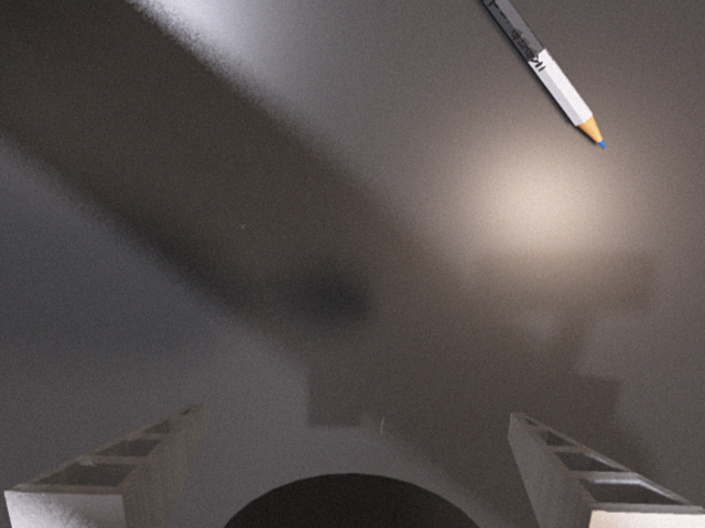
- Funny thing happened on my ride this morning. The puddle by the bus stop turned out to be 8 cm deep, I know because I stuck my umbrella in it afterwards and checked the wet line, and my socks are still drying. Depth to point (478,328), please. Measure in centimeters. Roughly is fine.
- 23 cm
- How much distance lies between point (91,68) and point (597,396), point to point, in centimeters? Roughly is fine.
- 30 cm
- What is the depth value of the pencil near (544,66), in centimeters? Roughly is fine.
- 19 cm
